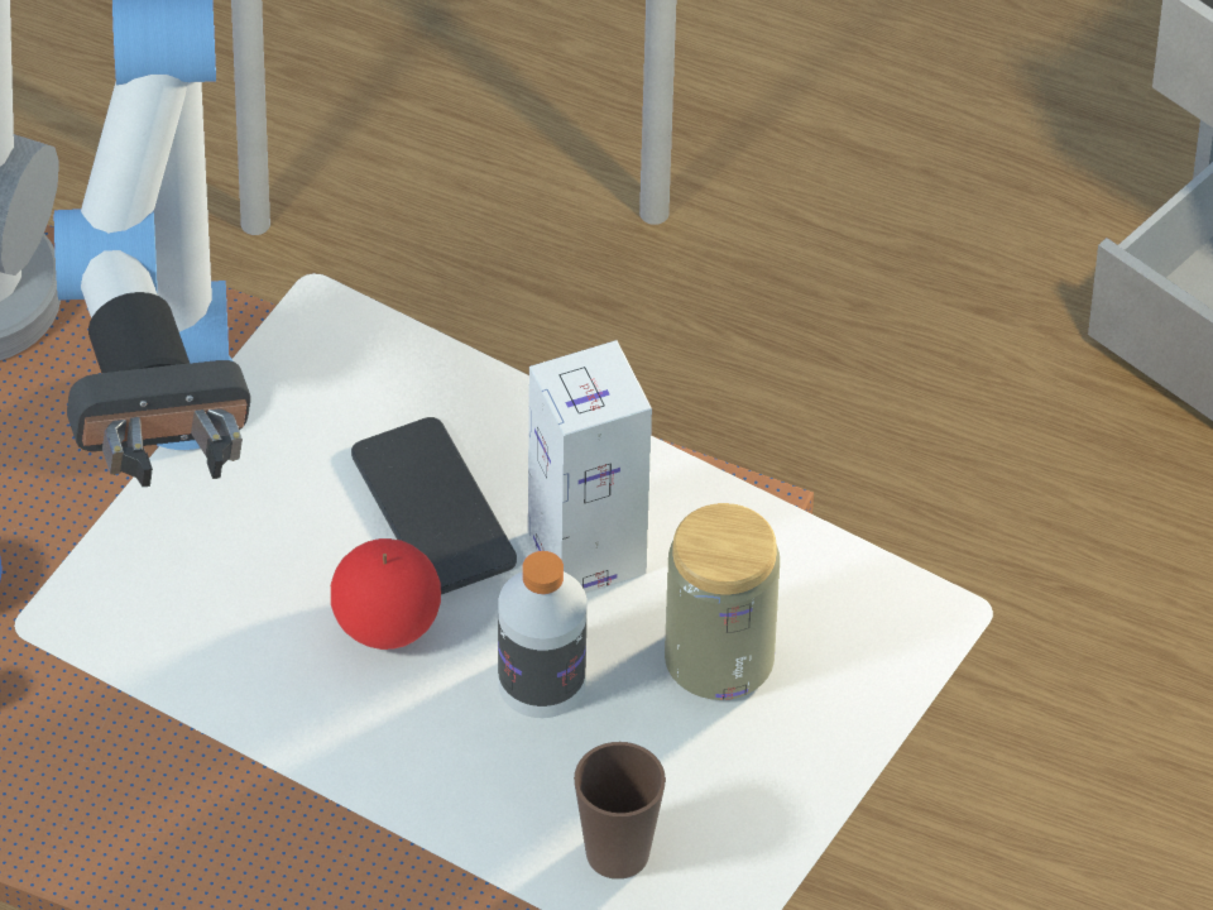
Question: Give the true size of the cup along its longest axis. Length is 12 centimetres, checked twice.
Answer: 12 centimetres.

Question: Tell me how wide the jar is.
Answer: 10 centimetres.

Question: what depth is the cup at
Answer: 585 centimetres.

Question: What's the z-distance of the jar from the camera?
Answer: 584 centimetres.

